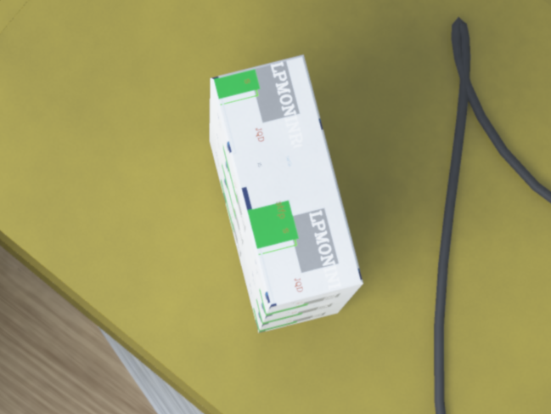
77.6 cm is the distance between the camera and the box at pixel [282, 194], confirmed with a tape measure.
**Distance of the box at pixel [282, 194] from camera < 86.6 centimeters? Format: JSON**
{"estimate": true}

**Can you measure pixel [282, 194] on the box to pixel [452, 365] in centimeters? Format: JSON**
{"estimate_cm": 17.2}

